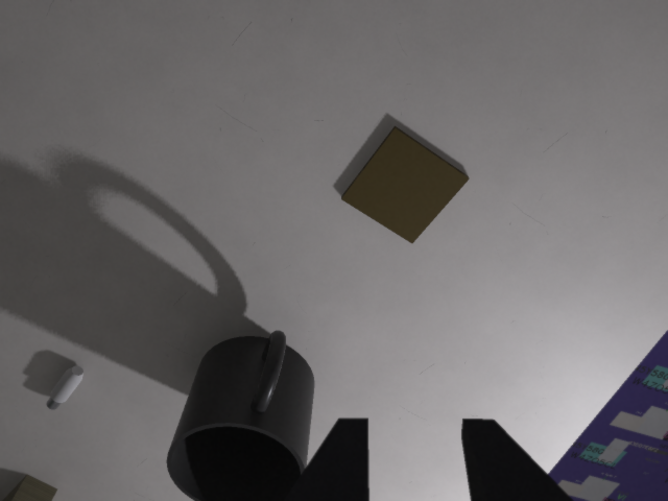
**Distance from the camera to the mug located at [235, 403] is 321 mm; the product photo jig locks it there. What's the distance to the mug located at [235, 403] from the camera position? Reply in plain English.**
The depth is 321 mm.

